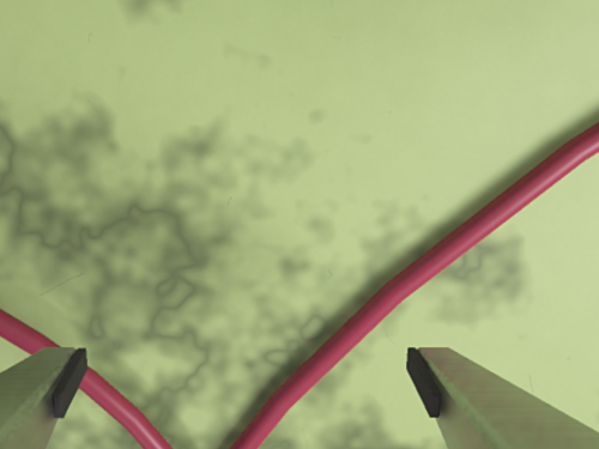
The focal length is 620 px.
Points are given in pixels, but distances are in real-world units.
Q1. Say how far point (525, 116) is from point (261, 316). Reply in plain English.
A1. The distance is about 85 mm.

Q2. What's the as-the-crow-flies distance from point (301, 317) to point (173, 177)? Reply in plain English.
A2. Just about 51 mm.

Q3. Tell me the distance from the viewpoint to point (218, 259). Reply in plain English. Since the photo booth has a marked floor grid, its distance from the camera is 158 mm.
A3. Based on your figure, 158 mm.

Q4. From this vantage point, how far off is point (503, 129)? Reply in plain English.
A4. 152 mm from the camera.

